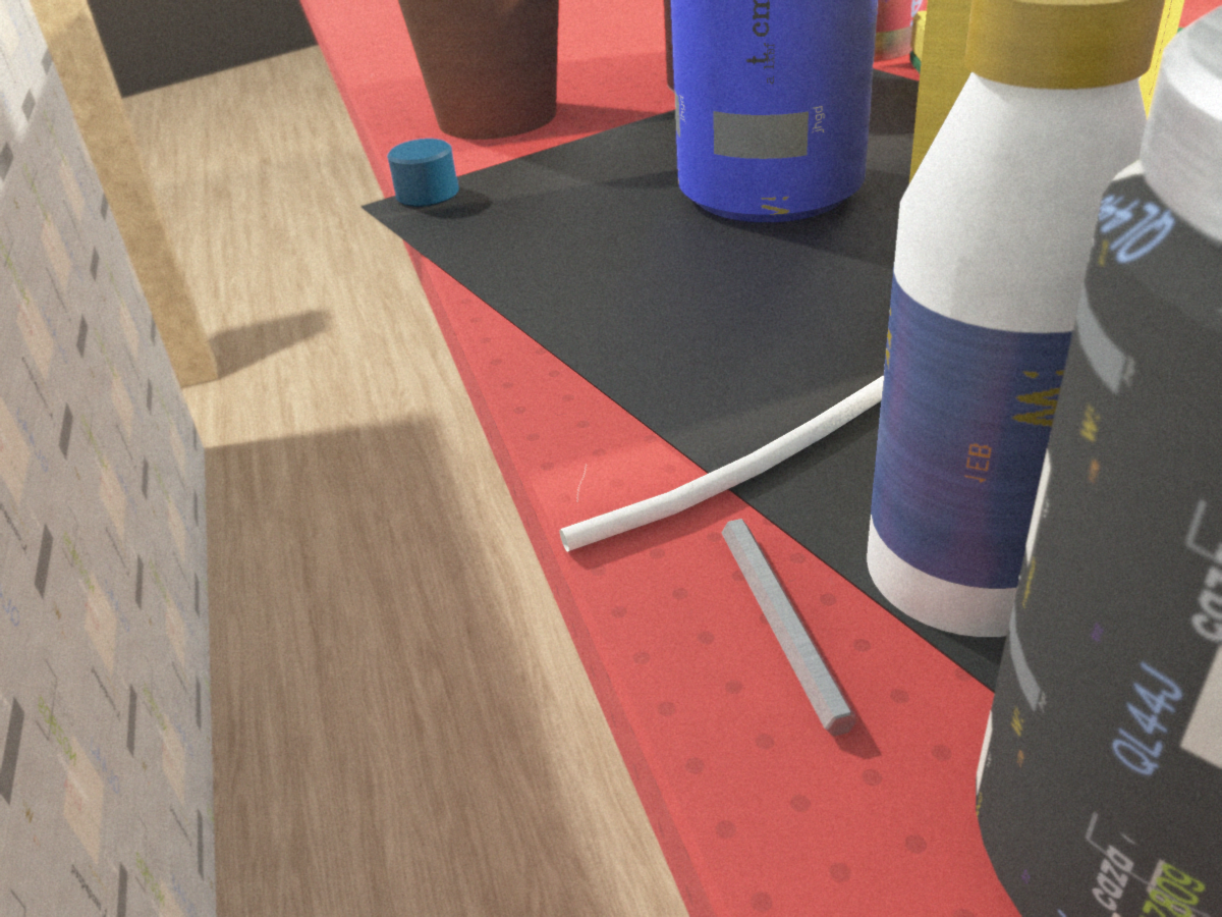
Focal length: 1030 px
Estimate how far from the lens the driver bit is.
22.9 cm
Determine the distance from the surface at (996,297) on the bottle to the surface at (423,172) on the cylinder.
31.5 cm
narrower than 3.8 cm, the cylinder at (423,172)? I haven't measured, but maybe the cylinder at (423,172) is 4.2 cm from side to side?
yes
